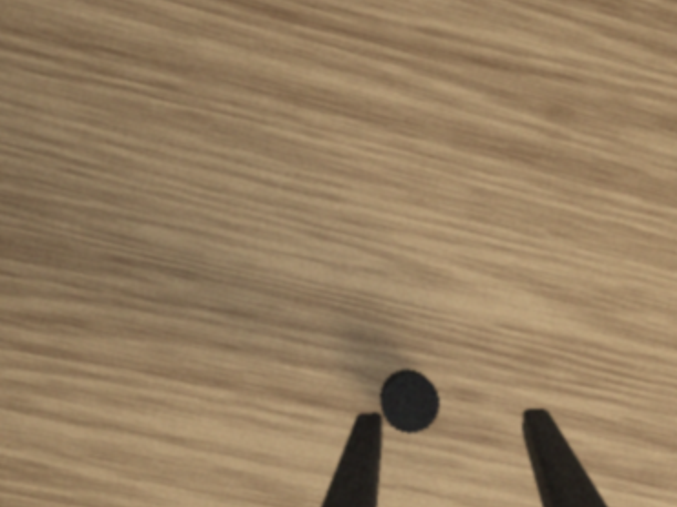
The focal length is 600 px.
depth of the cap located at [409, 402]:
16 centimetres
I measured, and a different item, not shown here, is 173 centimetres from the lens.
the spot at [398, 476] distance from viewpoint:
18 centimetres
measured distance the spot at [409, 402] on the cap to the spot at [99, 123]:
12 centimetres
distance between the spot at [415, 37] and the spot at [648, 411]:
14 centimetres
